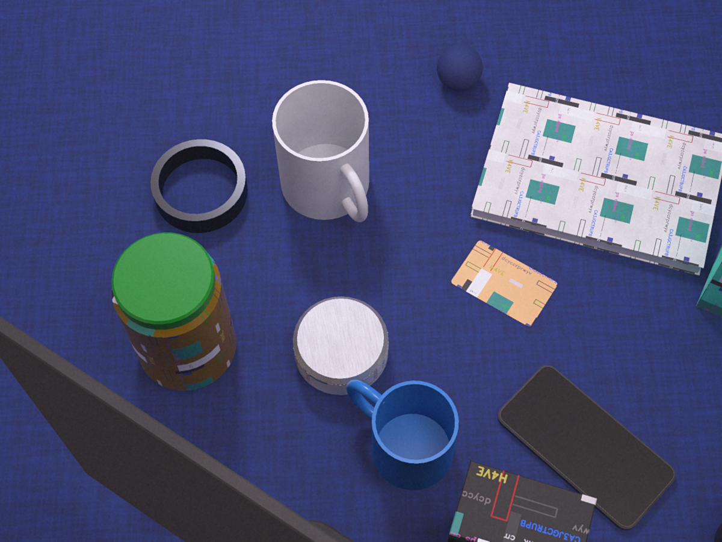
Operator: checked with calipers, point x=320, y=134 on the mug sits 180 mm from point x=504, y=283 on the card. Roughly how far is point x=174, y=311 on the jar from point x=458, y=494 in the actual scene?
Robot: ~227 mm
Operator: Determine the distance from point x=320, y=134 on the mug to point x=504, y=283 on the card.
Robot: 180 mm
